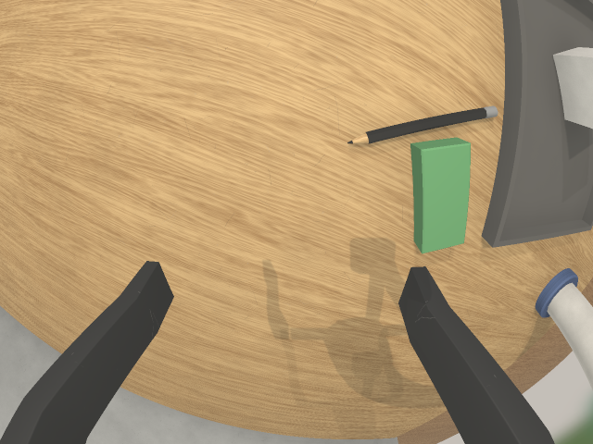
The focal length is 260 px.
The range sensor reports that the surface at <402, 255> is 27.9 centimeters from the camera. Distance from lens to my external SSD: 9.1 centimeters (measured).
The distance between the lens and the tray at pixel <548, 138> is 19.4 centimeters.
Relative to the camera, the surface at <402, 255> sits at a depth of 27.9 centimeters.
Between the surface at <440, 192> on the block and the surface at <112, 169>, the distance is 33.7 centimeters.
